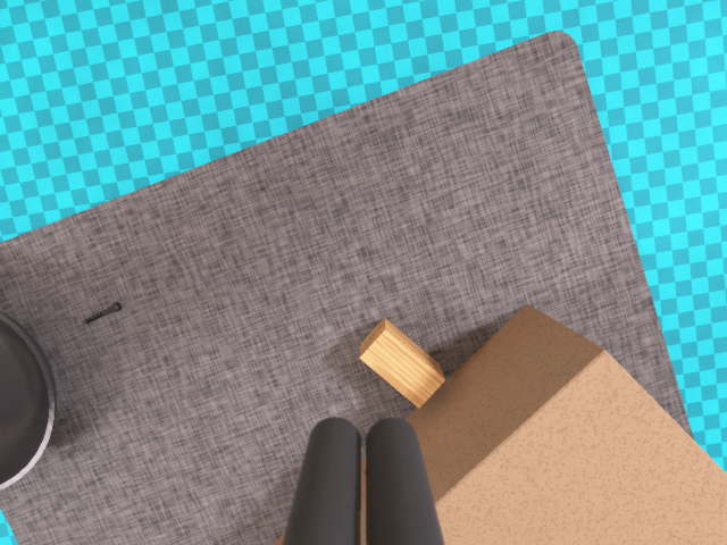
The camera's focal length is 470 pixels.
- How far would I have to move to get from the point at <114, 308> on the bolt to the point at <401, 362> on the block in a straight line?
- My estimate is 17.5 cm.
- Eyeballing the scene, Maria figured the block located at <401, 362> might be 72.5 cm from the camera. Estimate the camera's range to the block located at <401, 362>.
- Depth: 25.9 cm.
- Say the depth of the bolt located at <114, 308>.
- Depth: 28.2 cm.
